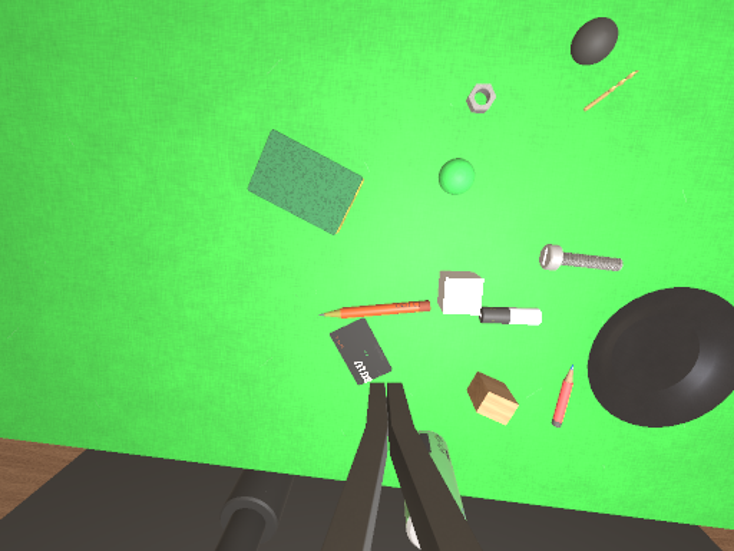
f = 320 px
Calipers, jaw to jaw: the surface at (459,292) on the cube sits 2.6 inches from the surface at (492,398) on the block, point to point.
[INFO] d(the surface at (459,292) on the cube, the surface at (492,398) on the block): 2.6 inches
